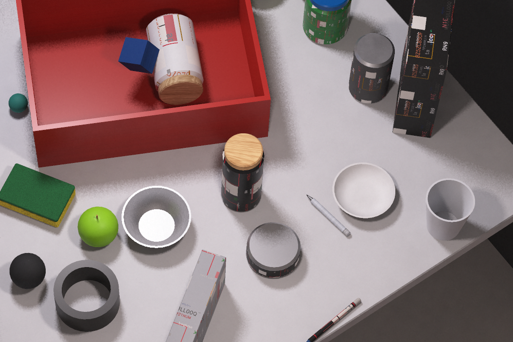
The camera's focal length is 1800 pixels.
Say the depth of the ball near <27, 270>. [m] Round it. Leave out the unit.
2.8

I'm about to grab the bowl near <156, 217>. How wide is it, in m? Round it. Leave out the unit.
0.1

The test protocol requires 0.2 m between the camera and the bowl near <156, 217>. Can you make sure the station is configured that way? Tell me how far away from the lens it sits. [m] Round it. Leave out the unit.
2.9

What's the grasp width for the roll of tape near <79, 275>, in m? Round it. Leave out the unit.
0.1

